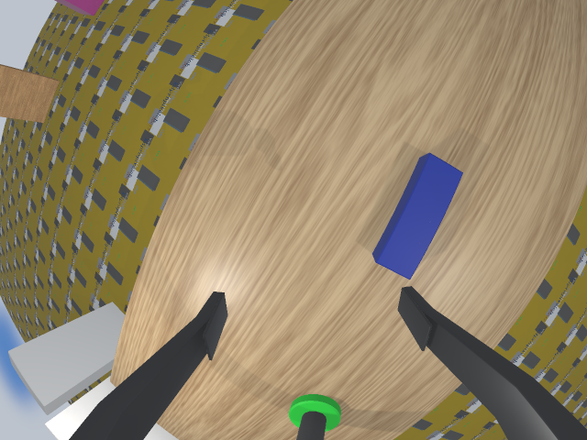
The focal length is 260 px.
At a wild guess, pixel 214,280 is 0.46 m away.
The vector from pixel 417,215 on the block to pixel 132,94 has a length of 1.76 m.
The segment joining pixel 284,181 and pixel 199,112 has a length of 1.14 m.
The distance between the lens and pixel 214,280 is 0.38 m.
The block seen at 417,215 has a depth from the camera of 0.27 m.
